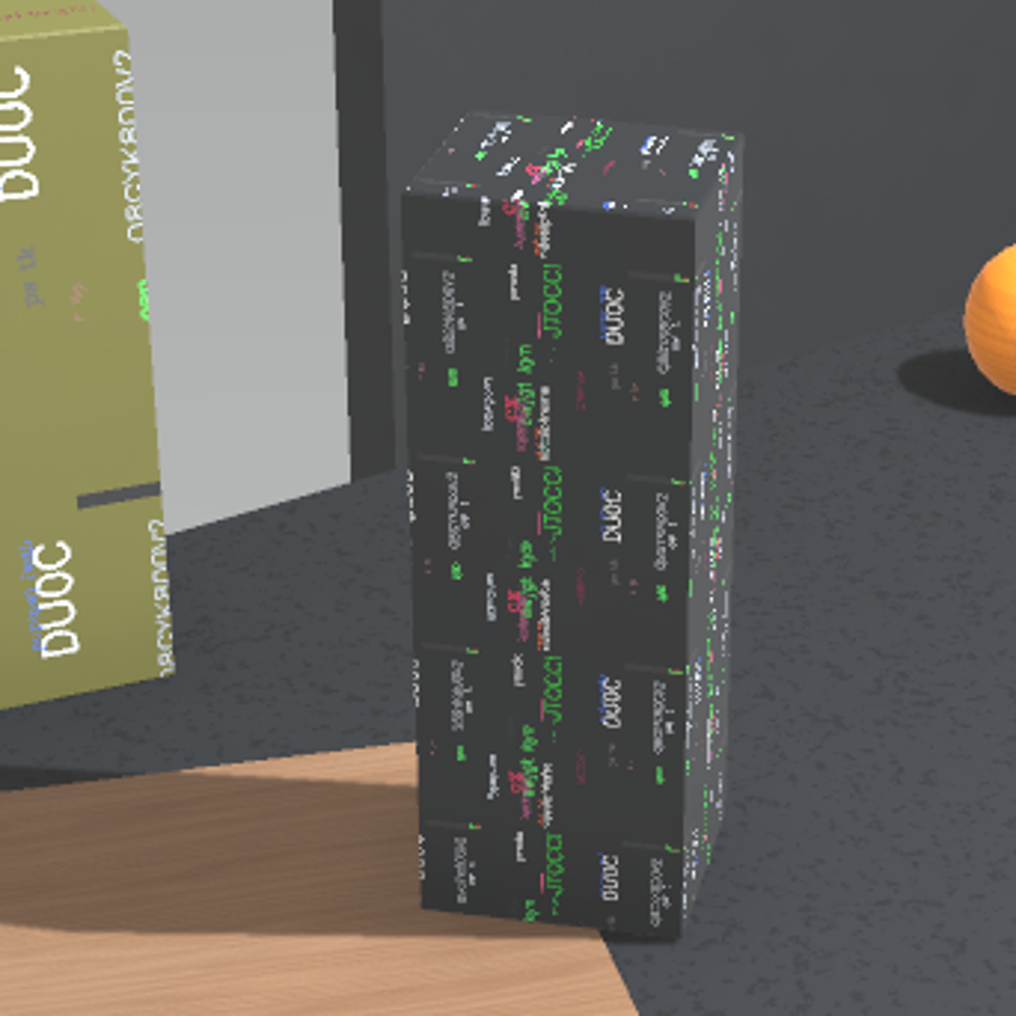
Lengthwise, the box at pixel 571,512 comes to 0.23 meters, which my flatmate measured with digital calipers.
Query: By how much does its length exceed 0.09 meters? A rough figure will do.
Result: 0.14 meters
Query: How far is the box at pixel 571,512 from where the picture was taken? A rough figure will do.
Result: ~0.82 meters
